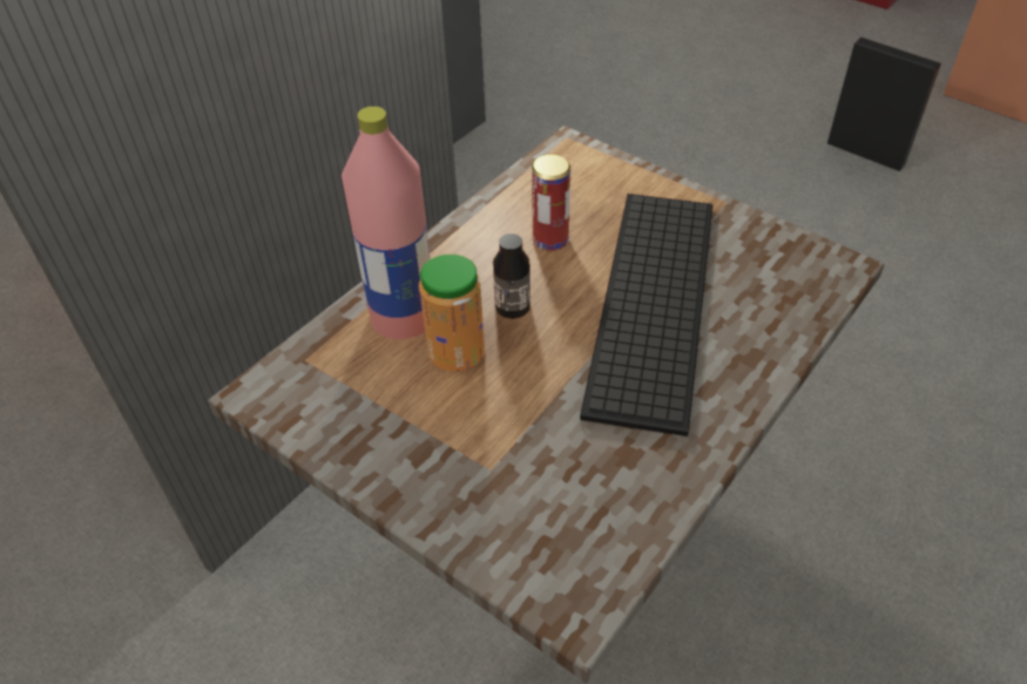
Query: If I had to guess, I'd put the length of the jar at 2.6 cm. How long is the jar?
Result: 14.9 cm
